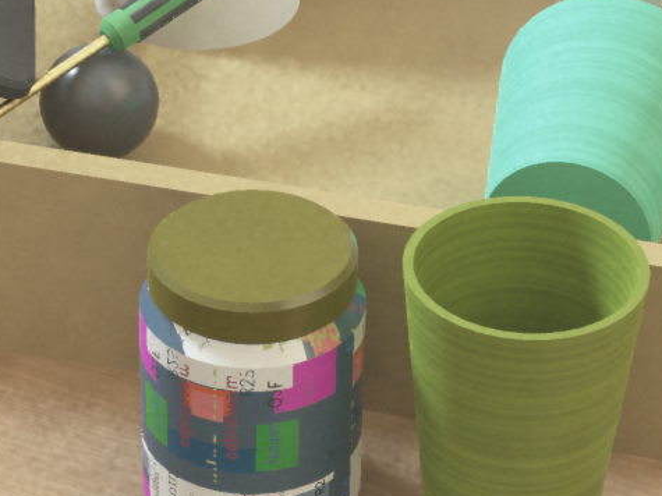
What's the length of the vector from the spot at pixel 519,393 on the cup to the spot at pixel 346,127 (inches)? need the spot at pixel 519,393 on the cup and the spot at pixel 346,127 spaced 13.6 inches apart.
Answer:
11
